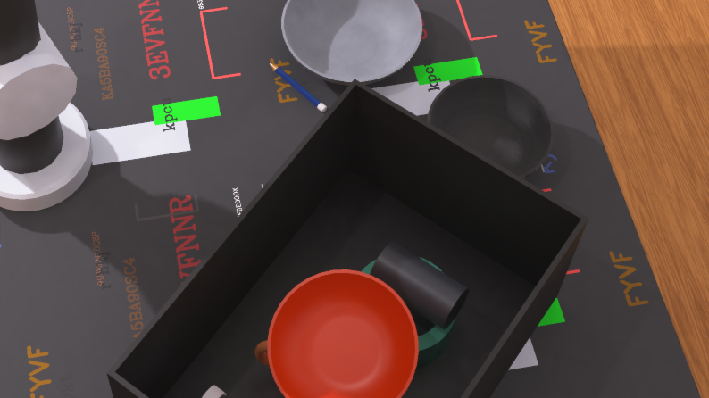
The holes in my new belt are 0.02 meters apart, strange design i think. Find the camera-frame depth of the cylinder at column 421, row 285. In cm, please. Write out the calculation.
True size ~ 9.1 cm
Edge pixels: (376, 259), (459, 311)
Size in pixels = sqrt((459 - 376)**2 + (311 - 259)**2) = 98 px
Focal length ~ 1330 px
Depth = focal length * true size / size in pixels = 1330 * 9.1 / 98 = 123.5 cm
